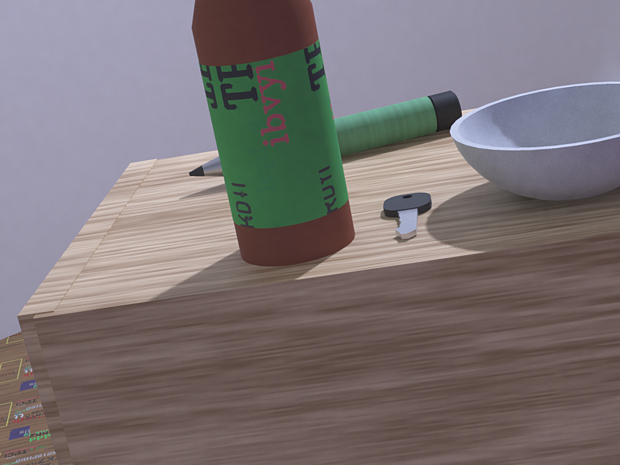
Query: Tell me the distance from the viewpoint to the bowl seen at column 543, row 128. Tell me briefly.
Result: Depth: 20.8 in.
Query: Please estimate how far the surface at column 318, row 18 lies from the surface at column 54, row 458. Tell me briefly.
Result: Close to 76.2 in.
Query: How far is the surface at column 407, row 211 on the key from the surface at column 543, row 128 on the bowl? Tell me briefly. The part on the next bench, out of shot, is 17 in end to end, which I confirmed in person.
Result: Around 2.9 in, point to point.
